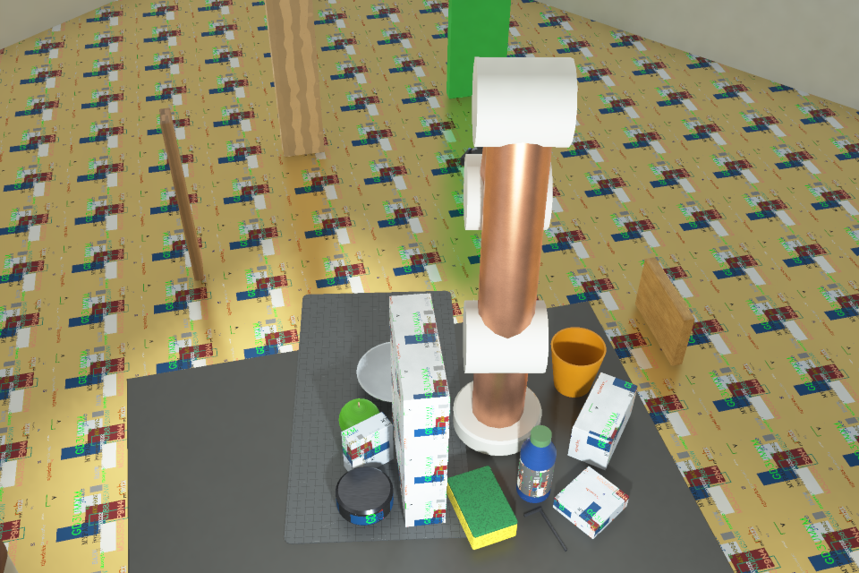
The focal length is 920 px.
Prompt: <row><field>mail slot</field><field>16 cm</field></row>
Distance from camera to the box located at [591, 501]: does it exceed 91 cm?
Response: yes

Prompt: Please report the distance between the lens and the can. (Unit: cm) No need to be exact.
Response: approx. 135 cm

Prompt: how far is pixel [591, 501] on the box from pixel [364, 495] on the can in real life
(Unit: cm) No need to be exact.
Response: approx. 33 cm

